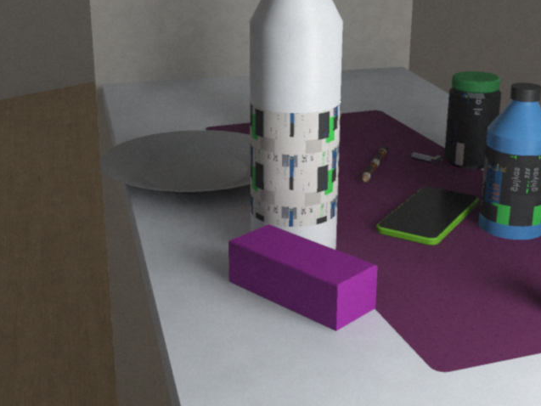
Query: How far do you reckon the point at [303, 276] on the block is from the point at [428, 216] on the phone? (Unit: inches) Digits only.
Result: 10
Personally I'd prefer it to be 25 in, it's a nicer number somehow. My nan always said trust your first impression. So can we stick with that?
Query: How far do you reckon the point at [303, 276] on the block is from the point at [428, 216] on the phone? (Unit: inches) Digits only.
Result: 10
